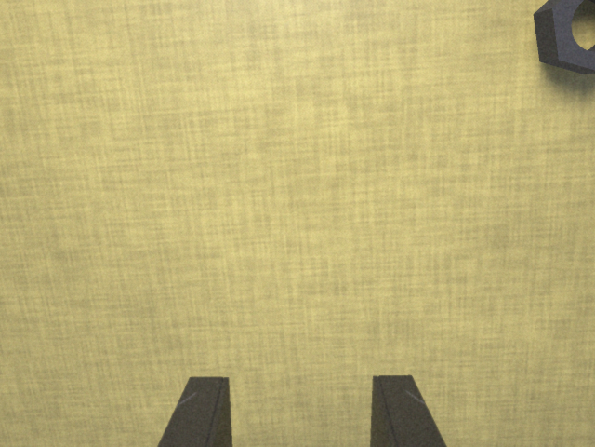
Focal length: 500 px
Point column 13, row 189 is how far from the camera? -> 0.225 metres.
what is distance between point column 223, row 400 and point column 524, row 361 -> About 0.197 metres apart.
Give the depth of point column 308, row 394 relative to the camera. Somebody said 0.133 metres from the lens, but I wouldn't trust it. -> The camera is 0.248 metres from point column 308, row 394.
